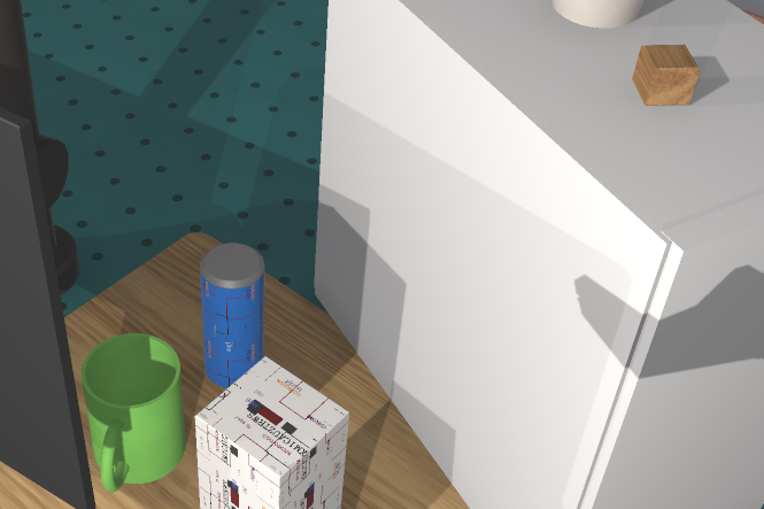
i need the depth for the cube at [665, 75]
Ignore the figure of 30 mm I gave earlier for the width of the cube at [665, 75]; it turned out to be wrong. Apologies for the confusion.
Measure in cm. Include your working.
Real size ≈ 3.6 cm
Edge pixels: (633, 75), (697, 75)
Size in the image = 697 - 633 = 64 px
Focal length ≈ 1110 px
Distance = focal length · real size / size in the image = 1110 · 3.6 / 64 = 62.4 cm
